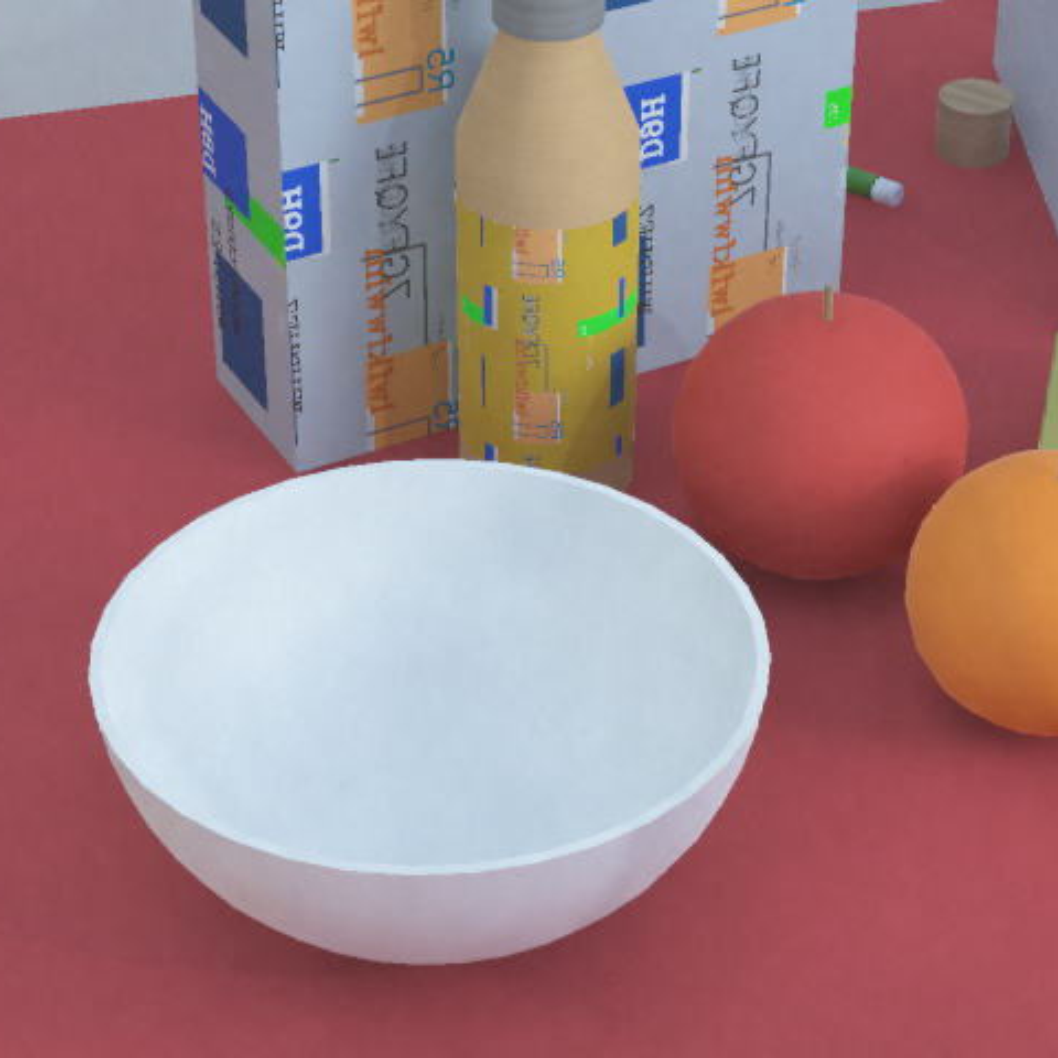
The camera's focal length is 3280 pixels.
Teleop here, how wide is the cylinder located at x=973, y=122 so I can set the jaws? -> approx. 1 inch
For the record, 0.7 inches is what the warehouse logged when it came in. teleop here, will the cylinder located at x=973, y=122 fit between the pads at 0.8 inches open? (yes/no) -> yes
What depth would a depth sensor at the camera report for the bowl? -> approx. 24.4 inches
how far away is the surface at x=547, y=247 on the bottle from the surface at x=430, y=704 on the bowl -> approx. 3.7 inches
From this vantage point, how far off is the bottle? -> approx. 25.3 inches
